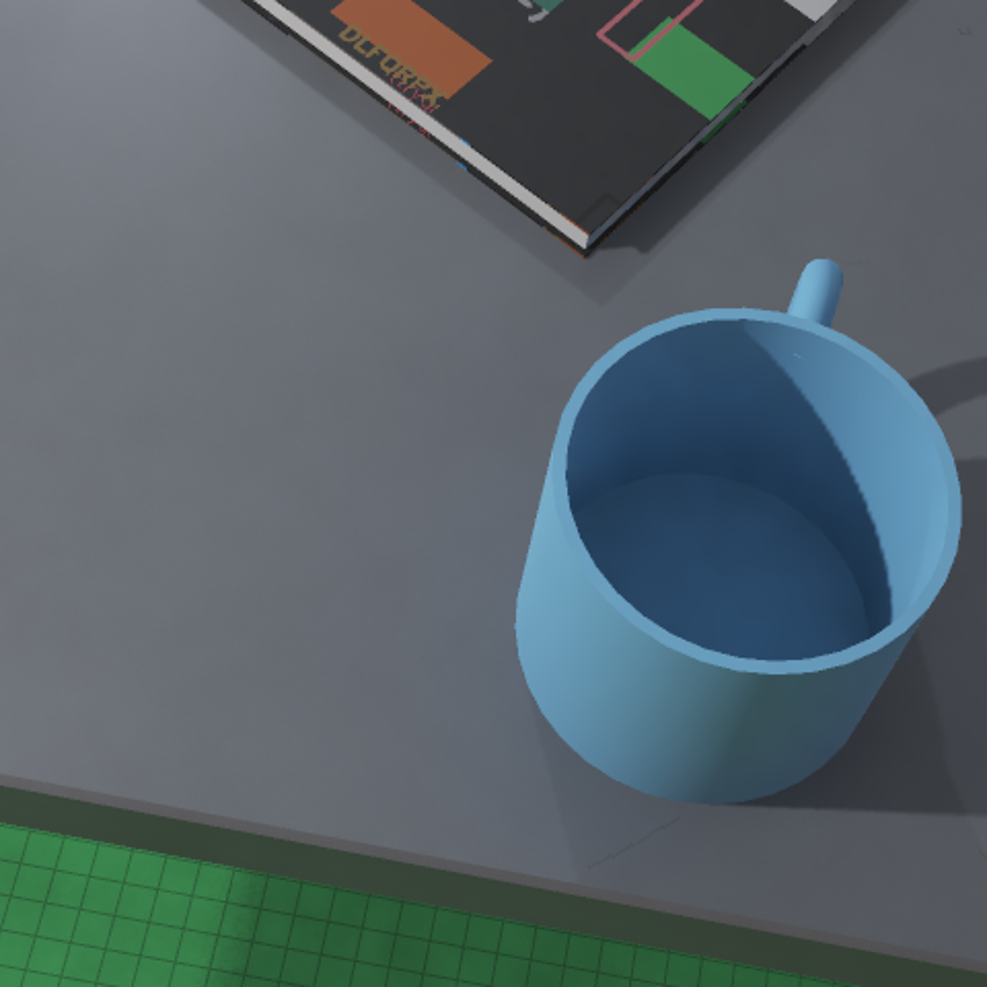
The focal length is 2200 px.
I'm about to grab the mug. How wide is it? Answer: 114 millimeters
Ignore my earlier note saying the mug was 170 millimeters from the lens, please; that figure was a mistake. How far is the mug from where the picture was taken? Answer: 547 millimeters
